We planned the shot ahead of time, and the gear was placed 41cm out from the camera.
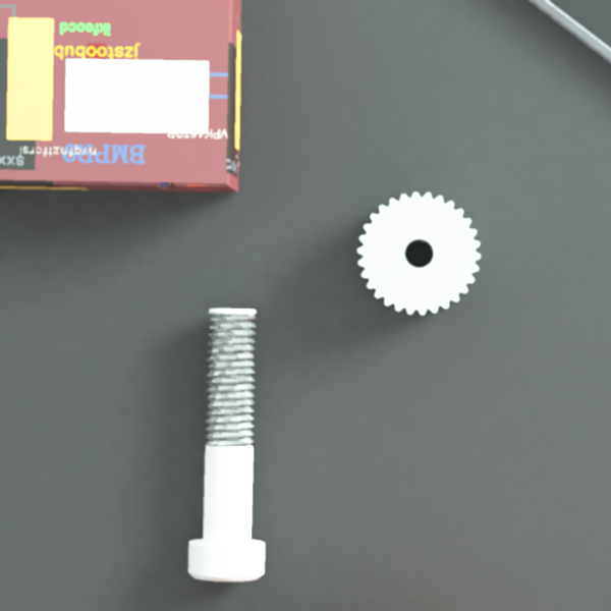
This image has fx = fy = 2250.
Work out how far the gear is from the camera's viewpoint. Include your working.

Distance from the camera = 41.0 cm, as given
Answer: 41.0 cm
